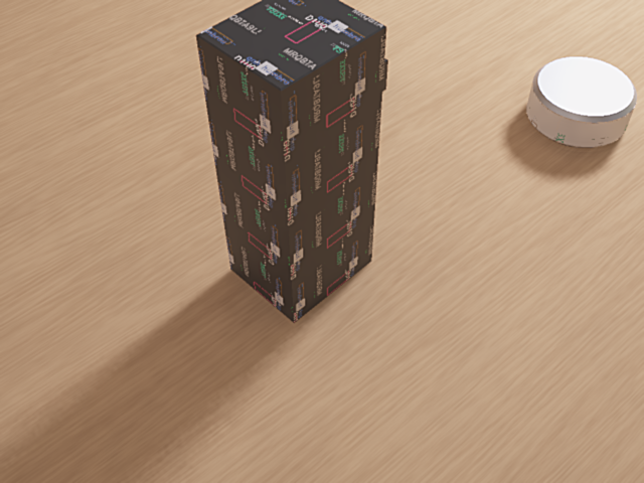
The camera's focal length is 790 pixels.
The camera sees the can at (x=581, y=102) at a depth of 64 cm.
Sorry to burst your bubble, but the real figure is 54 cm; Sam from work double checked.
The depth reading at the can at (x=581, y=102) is 54 cm.
